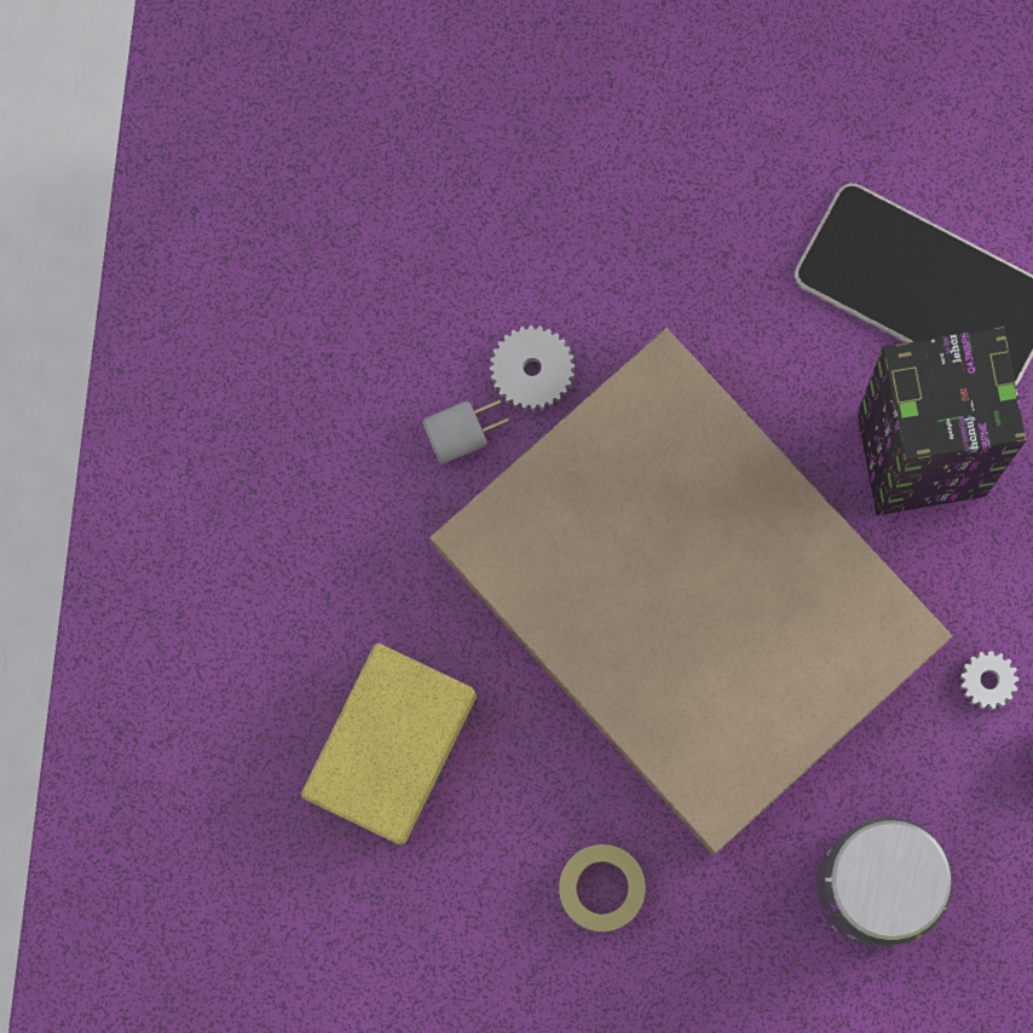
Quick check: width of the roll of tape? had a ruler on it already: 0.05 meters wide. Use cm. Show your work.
Actual size ~ 5.0 cm (your figure)
No estimate is needed, so the answer is 5.0 cm.
